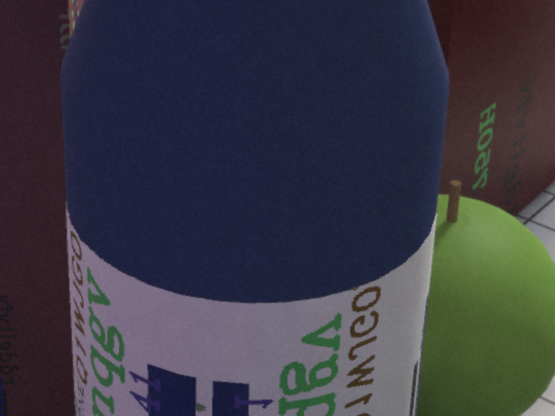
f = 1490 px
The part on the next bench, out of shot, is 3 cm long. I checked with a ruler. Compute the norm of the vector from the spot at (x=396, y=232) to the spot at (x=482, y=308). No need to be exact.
Around 12 cm
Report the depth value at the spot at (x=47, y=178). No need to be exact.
Around 28 cm
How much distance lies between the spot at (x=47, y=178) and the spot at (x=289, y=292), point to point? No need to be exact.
Around 8 cm
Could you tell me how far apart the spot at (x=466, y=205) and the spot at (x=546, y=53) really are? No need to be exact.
Around 9 cm
